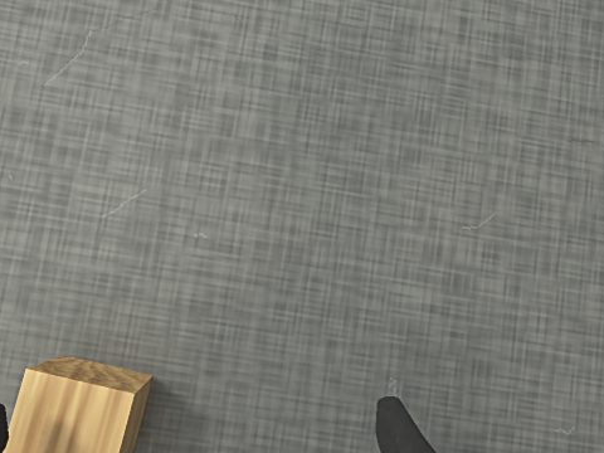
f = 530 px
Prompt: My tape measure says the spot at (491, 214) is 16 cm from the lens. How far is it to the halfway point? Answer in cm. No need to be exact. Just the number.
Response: 8

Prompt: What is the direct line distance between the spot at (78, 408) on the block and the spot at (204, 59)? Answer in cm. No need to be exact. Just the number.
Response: 10

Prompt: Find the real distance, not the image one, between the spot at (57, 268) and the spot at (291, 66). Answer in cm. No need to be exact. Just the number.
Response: 9

